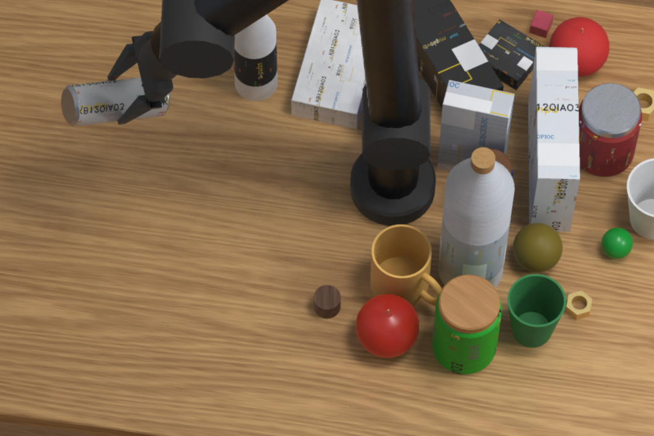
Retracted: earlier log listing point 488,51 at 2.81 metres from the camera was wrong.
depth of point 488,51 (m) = 3.65
